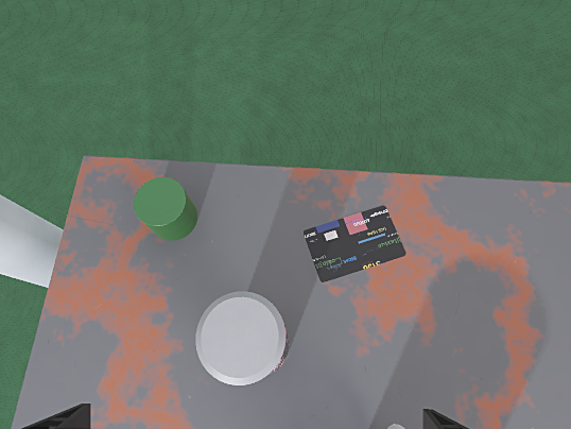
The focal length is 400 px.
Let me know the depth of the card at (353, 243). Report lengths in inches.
15.1 inches
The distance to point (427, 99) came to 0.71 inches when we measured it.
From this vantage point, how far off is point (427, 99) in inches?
About 55.5 inches, going by the photo. Is 0.71 inches a typo?
